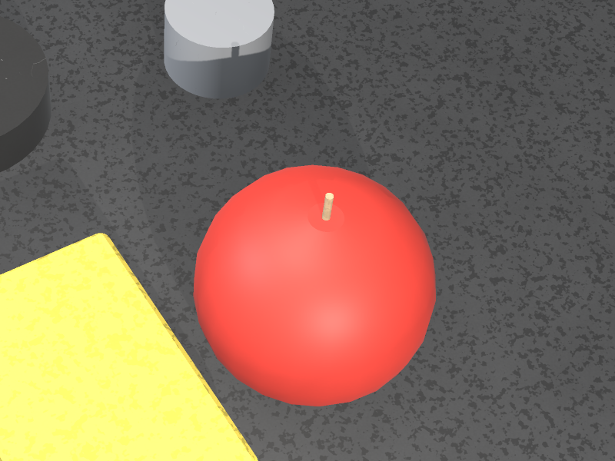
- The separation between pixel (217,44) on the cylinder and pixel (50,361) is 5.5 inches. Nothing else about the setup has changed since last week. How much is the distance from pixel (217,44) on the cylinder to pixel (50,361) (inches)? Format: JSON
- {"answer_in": 5.5}
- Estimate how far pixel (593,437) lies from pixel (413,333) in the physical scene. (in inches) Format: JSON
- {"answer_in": 3}
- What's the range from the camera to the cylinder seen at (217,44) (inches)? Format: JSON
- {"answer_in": 18.4}
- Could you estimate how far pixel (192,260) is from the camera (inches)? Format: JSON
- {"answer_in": 17.4}
